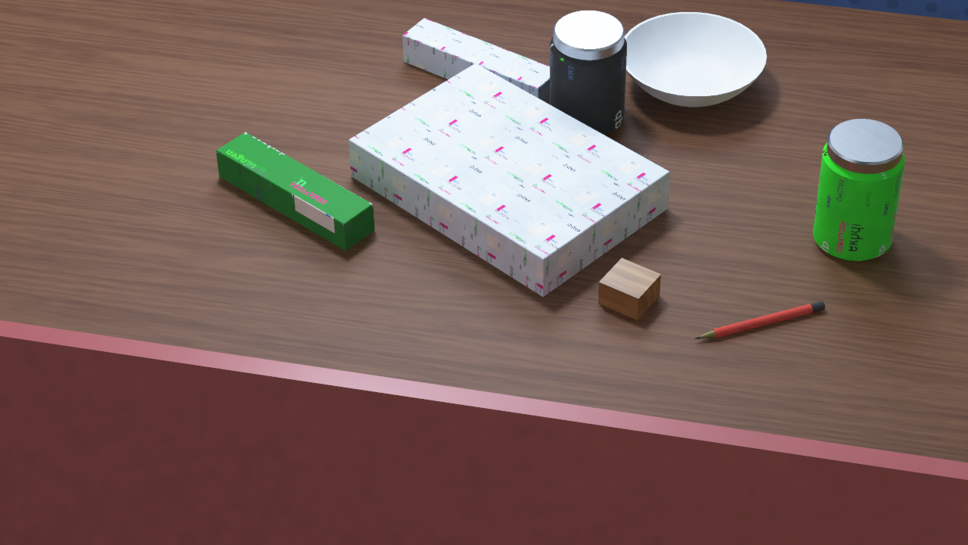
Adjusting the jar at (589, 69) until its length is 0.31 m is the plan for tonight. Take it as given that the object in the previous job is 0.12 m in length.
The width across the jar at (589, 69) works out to 0.08 m.
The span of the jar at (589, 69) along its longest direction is 0.12 m.
